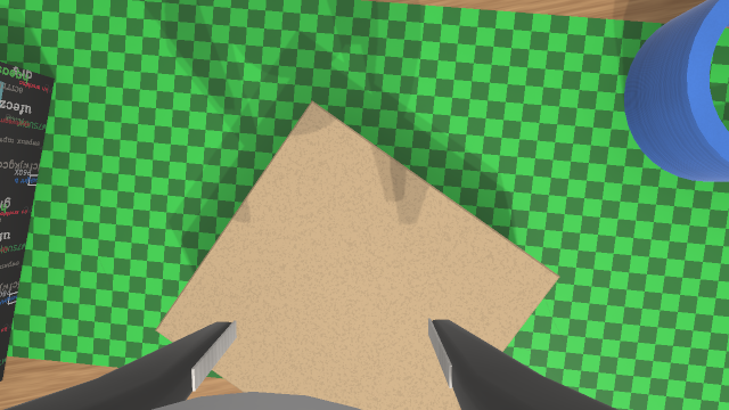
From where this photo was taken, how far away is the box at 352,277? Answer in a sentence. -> In camera coordinates, the box at 352,277 has a depth of 19 centimetres.
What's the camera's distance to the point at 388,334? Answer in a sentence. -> The point at 388,334 sits 19 centimetres from the camera.
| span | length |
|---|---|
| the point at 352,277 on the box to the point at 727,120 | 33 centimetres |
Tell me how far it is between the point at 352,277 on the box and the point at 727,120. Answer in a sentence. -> The point at 352,277 on the box and the point at 727,120 are 33 centimetres apart.
